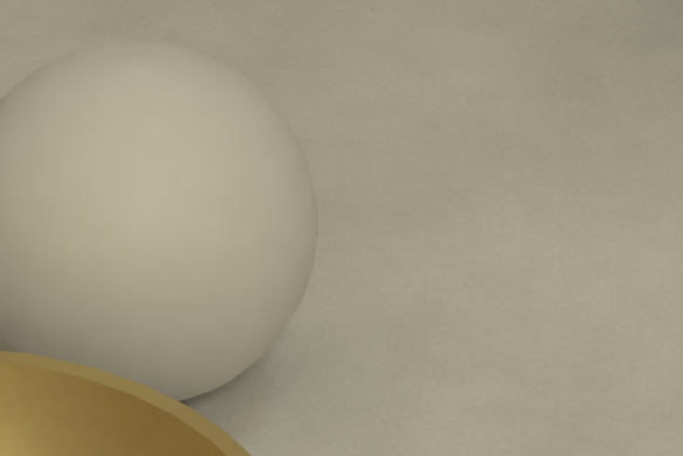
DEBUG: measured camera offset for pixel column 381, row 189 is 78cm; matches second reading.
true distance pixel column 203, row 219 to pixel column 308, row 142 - 11.5cm
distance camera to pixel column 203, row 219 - 68cm
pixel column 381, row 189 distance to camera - 78cm
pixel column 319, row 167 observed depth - 78.6cm
